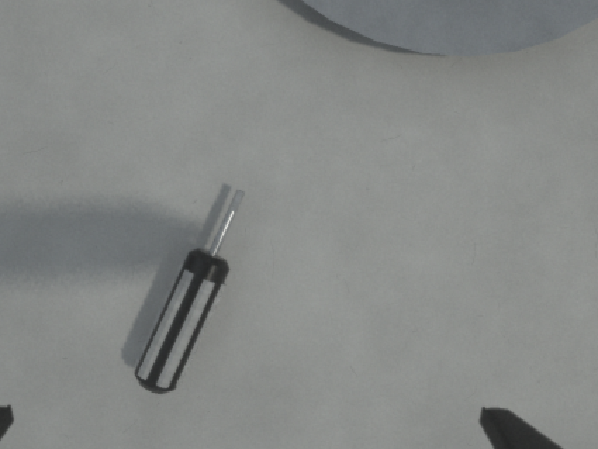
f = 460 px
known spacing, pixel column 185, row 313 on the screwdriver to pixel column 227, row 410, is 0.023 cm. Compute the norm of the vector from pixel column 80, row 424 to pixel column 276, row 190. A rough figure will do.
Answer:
Approximately 14 cm
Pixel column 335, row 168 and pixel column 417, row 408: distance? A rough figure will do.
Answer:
Approximately 13 cm
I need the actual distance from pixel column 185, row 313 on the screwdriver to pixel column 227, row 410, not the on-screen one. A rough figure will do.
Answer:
About 6 cm, going by the photo. Is 0.023 cm a typo?
